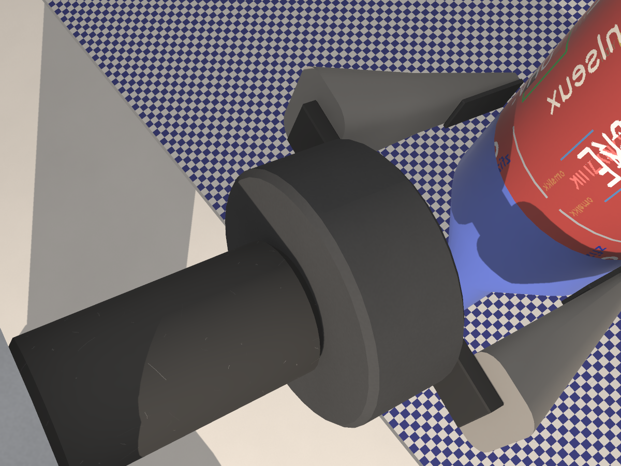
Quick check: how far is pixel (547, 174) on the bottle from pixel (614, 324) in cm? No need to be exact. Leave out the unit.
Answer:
107
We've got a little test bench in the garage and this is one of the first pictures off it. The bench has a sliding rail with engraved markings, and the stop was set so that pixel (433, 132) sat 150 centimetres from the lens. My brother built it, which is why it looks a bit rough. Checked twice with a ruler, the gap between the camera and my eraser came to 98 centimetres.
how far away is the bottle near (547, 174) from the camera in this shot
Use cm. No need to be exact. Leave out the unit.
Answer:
27
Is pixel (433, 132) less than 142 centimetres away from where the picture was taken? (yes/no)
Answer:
No.
